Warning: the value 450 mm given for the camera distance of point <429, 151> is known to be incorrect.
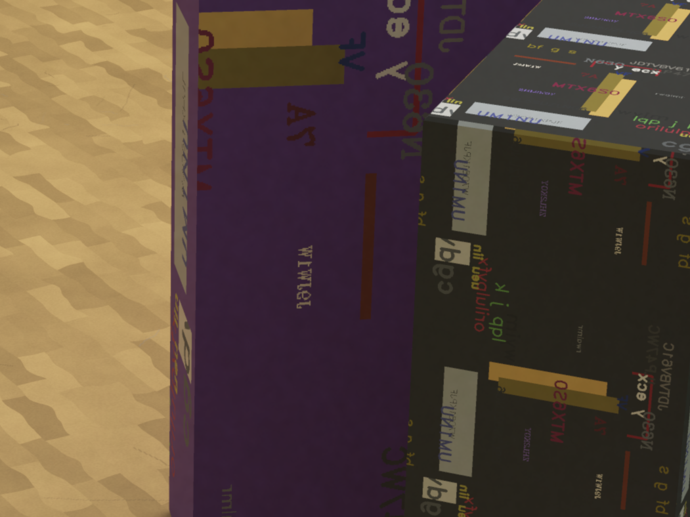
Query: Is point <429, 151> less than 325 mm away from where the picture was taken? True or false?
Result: False
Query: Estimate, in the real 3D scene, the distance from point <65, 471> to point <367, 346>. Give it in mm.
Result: 138
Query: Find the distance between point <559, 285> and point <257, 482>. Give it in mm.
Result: 261
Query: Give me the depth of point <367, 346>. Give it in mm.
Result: 740
